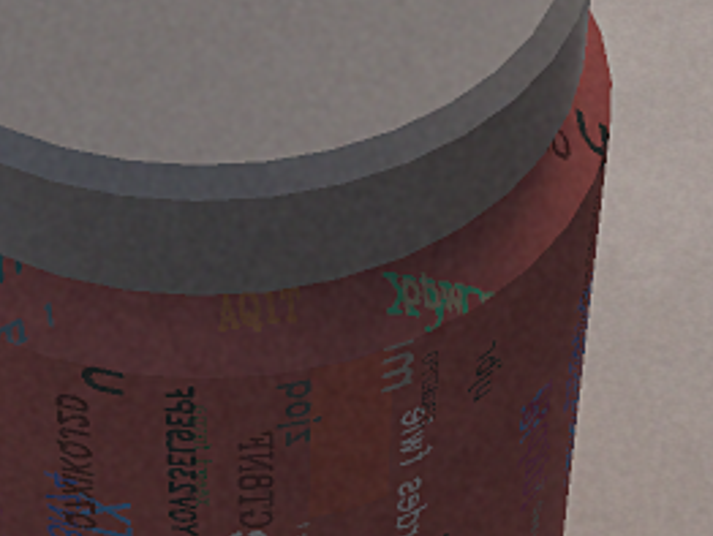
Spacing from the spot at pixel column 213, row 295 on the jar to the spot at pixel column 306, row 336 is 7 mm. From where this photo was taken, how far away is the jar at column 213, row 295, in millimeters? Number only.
208
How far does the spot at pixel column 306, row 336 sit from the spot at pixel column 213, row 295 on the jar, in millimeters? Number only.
7
